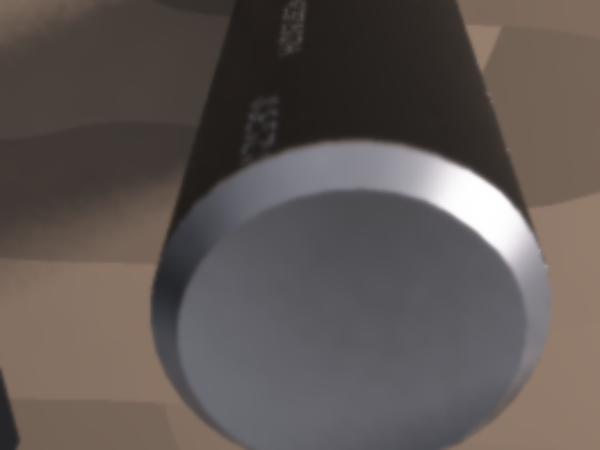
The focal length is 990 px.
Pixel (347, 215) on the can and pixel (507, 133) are 15 centimeters apart.
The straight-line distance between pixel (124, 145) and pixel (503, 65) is 10 centimeters.
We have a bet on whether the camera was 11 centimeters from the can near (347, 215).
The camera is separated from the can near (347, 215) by 12 centimeters.
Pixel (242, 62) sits 16 centimeters from the camera.
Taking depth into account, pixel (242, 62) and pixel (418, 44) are 3 centimeters apart.
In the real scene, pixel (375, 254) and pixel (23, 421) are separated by 22 centimeters, point to point.
